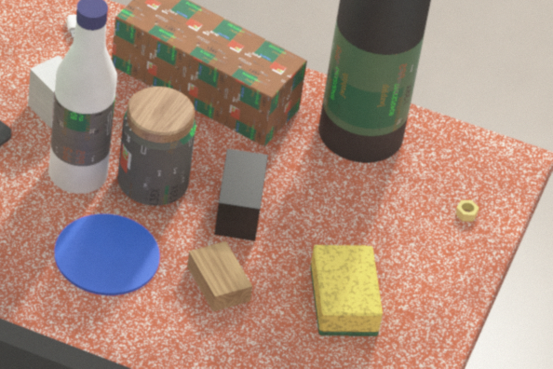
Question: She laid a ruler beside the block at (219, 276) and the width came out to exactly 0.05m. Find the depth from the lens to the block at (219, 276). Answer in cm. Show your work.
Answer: Actual size ≈ 5.0 cm, as given
Opposite edges: (200, 287), (239, 264)
Size in pixels = √((239 − 200)² + (287 − 264)²) = 45 px
Focal length ≈ 2860 px
Distance from the camera = focal length × actual size / size in pixels = 2860 × 5.0 / 45 = 317.8 cm
